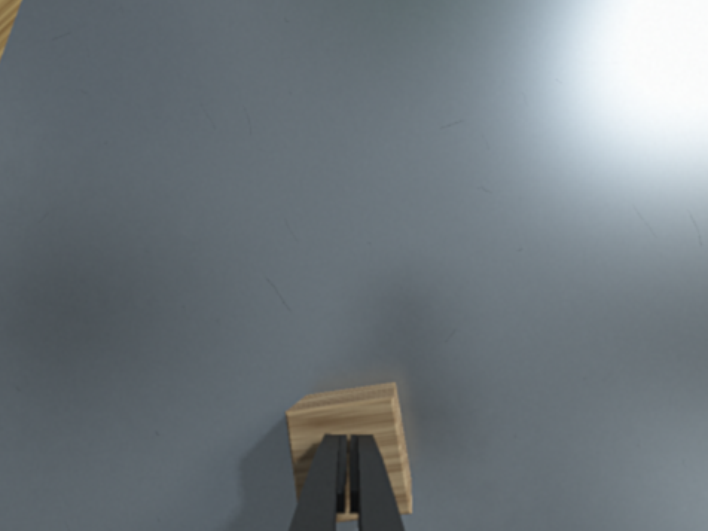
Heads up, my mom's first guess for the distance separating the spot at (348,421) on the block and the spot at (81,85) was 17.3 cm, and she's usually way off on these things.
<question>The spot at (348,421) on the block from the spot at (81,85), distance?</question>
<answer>Around 16.2 cm</answer>
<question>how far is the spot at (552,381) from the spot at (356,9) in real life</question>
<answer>Around 14.7 cm</answer>
